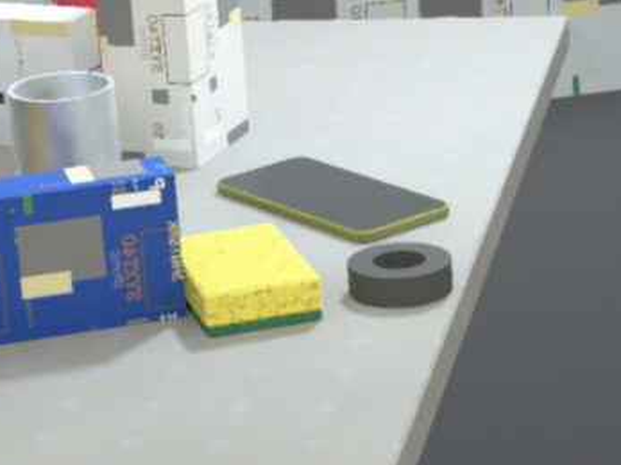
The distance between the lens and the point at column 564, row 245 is 4.17 m.
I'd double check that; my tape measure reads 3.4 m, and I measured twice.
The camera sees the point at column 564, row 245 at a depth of 3.4 m.
